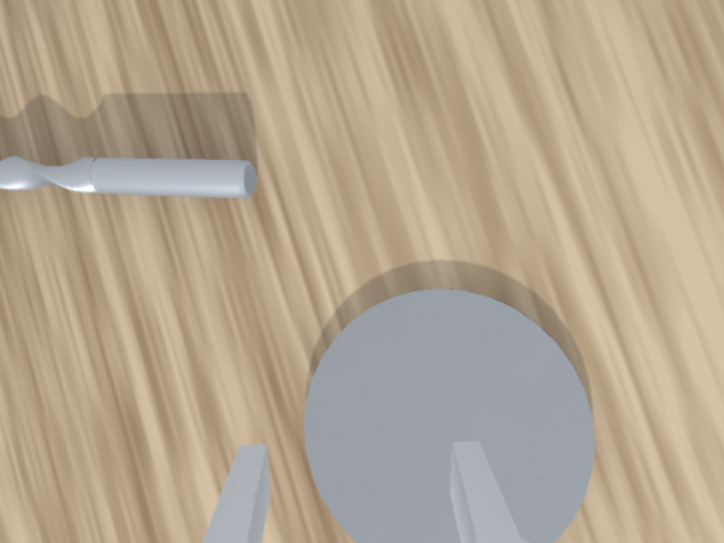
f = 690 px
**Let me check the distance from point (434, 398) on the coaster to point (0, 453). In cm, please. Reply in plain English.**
Just about 16.6 cm.

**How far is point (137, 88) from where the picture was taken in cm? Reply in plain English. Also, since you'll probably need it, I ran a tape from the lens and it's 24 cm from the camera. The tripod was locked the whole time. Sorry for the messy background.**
I'll go with the given 24 cm.

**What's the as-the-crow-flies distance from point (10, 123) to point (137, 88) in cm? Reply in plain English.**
I get 5.4 cm.

